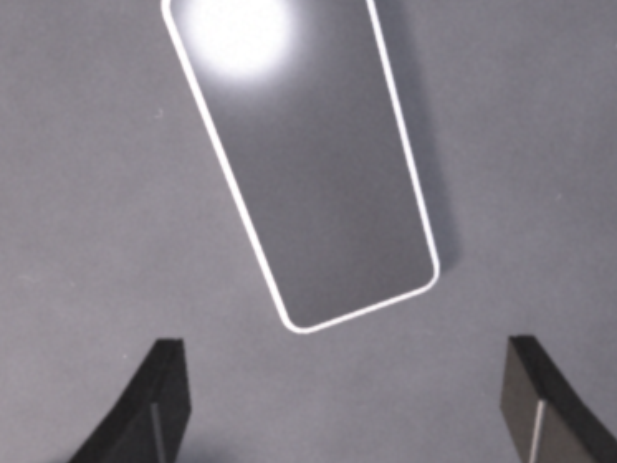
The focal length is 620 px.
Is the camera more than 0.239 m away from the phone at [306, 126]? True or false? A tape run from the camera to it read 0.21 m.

False

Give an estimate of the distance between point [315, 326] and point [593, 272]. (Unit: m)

0.12

